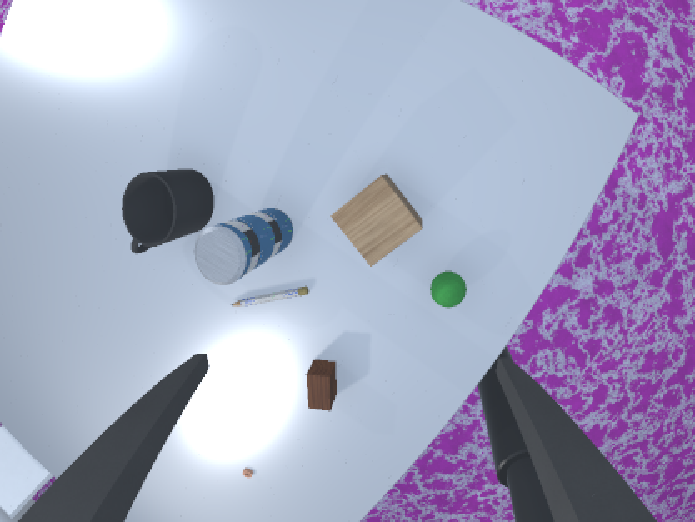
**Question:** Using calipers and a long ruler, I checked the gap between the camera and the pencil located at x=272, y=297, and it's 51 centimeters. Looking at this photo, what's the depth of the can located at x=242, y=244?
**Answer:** 34.6 centimeters

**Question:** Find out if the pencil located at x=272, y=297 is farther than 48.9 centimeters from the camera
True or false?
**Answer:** true

